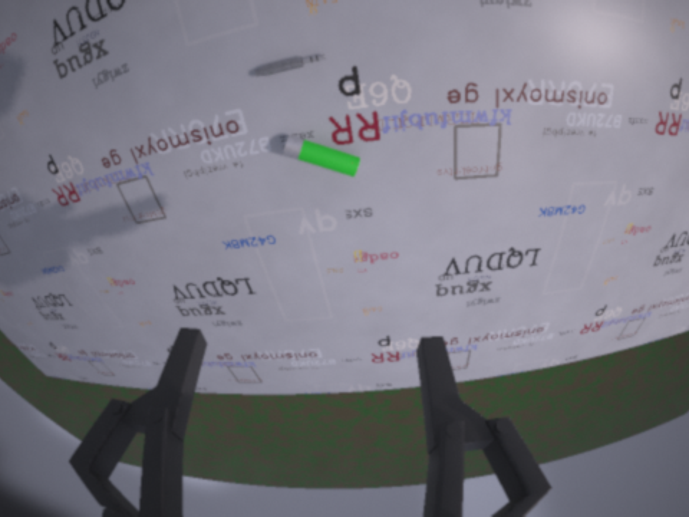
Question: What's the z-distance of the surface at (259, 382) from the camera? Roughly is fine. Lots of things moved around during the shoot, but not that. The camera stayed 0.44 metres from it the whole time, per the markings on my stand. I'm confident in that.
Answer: 0.44 metres

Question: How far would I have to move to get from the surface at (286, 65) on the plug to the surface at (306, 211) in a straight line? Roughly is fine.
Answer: 0.11 metres

